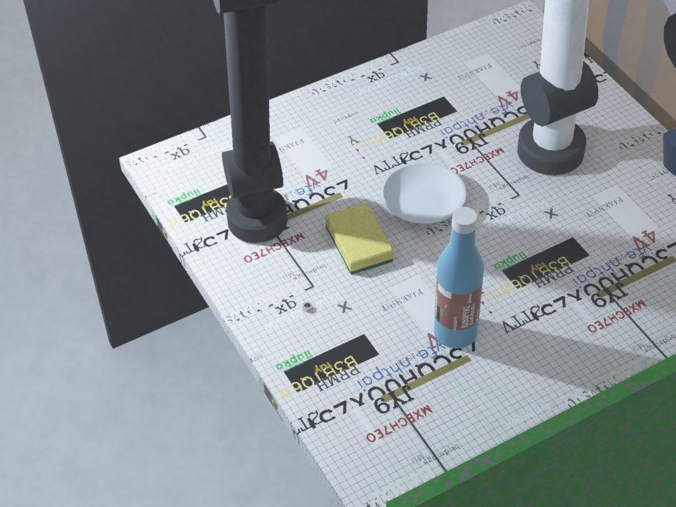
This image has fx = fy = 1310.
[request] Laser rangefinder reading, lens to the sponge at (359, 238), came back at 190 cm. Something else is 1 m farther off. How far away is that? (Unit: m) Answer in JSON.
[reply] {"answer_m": 2.9}
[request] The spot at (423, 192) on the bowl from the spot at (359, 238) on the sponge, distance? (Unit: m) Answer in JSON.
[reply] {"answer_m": 0.15}
